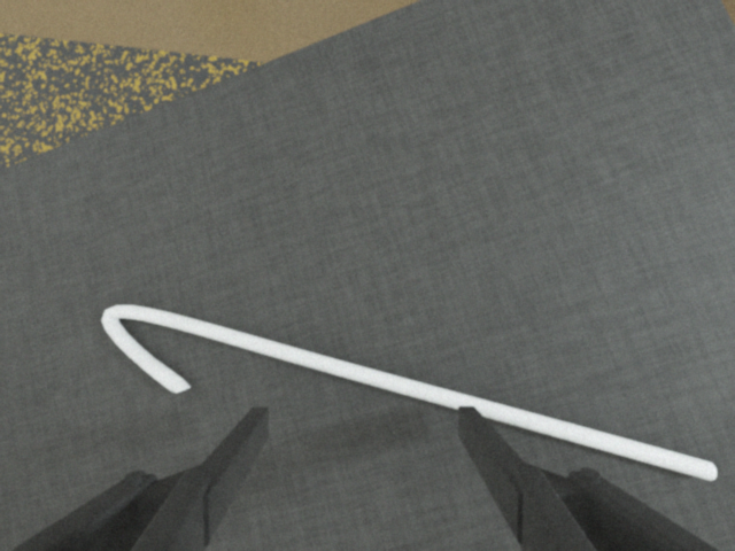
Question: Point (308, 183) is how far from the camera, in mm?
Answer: 174 mm

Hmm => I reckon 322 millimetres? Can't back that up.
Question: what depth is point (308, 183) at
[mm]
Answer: 174 mm

